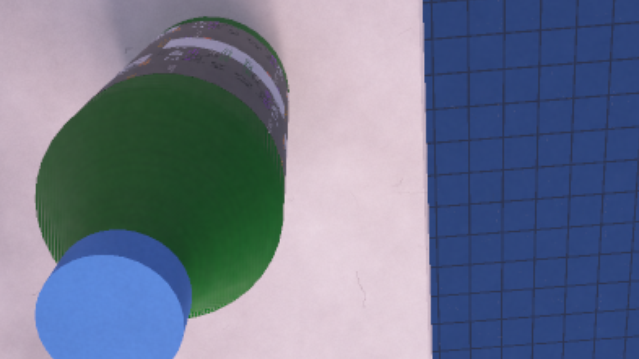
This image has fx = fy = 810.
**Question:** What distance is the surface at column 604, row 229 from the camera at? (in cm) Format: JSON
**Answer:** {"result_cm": 132.8}

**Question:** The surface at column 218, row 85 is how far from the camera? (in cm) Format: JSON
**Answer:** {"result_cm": 23.2}

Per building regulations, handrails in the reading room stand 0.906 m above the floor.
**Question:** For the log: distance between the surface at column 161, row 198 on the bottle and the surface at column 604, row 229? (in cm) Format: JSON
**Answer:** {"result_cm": 125.2}

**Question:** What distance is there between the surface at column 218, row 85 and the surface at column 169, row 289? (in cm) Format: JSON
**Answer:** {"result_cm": 8.8}

